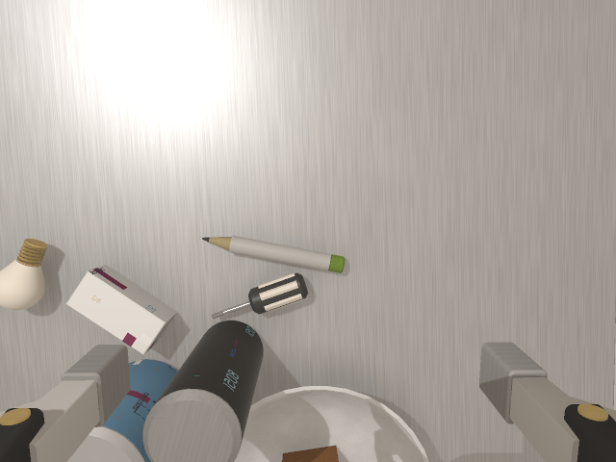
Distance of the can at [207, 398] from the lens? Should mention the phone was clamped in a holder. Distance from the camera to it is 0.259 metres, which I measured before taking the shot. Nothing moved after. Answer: 0.259 metres
